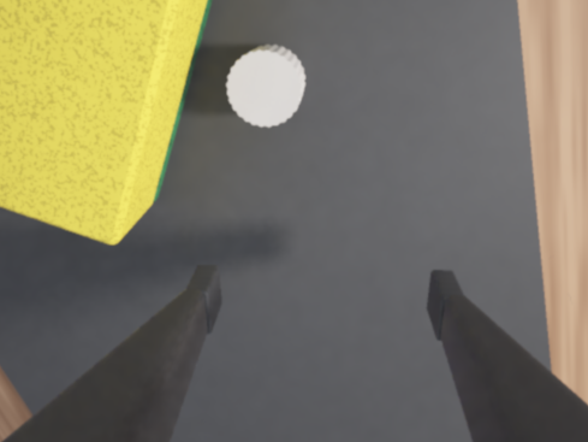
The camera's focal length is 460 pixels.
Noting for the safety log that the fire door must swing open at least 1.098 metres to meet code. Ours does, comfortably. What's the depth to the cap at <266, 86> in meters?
0.145
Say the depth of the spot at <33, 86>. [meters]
0.132
